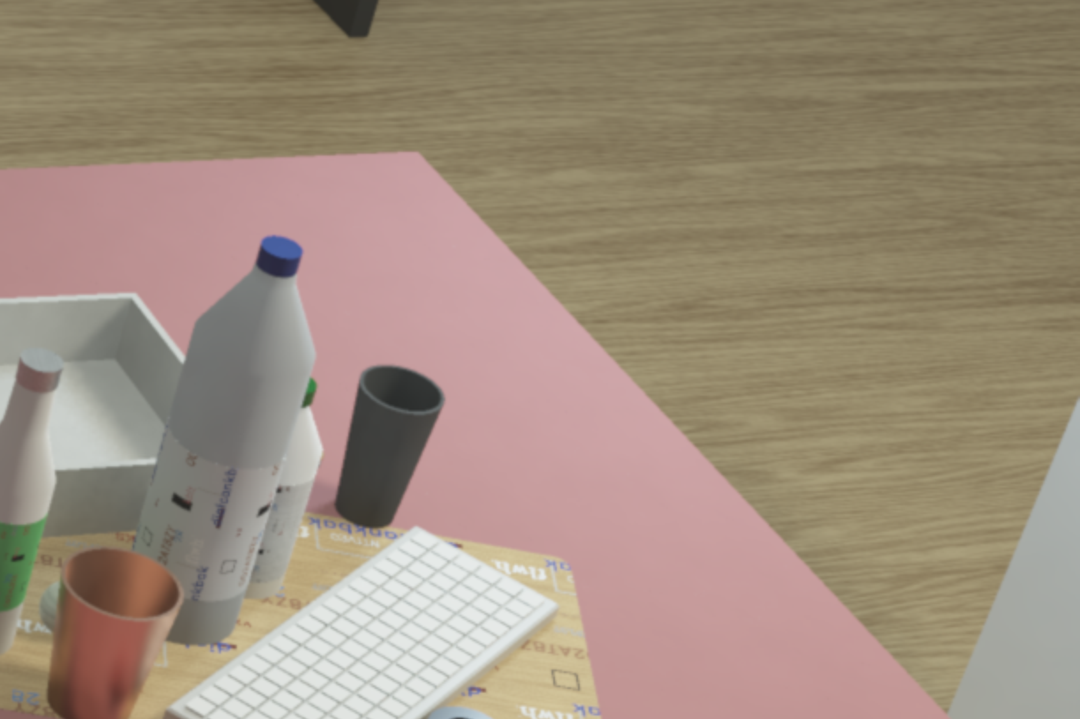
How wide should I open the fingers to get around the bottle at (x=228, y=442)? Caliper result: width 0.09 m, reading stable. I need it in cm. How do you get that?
True size: about 9.0 cm, as given
There's nothing to calculate: the width is 9.0 cm.
